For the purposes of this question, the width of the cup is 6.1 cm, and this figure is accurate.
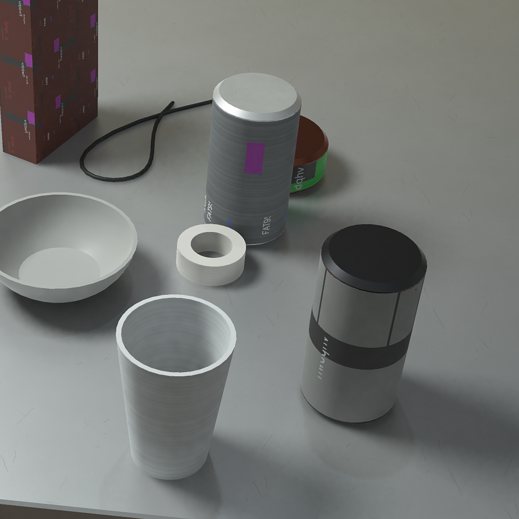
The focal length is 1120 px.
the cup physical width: 6.1 cm
